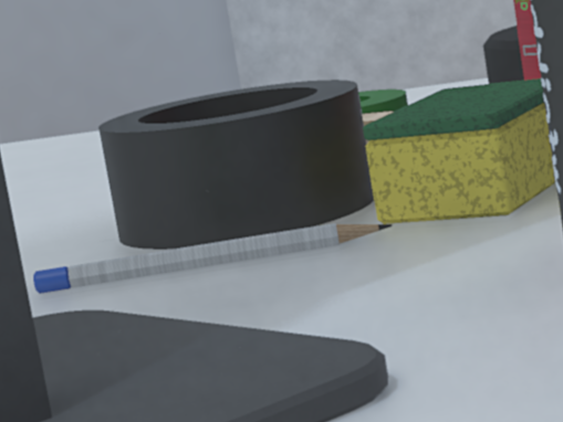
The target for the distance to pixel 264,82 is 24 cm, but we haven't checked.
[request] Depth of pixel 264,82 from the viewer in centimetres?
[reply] 491
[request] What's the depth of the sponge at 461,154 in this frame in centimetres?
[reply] 69
